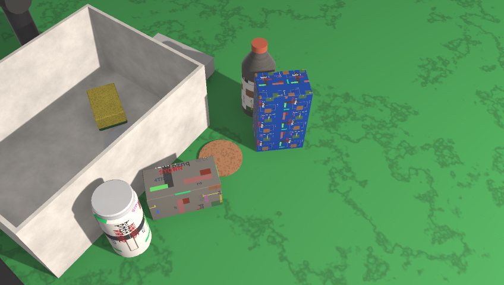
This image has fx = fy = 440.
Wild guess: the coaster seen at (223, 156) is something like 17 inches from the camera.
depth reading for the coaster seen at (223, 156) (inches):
34
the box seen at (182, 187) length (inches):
5
